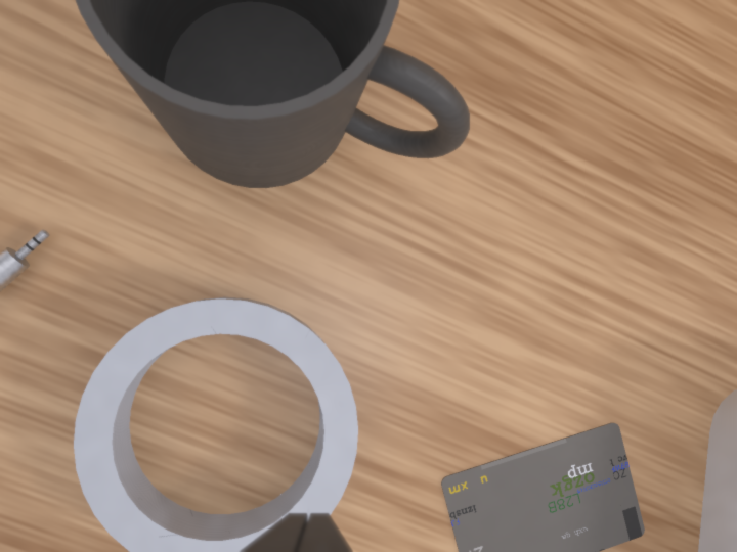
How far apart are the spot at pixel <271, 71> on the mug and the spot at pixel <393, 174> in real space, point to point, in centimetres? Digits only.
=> 6.5
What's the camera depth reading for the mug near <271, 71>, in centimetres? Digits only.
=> 23.6
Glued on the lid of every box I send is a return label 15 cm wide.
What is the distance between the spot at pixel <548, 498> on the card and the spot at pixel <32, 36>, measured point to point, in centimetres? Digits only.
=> 28.8
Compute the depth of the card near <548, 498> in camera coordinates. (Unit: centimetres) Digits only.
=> 25.6
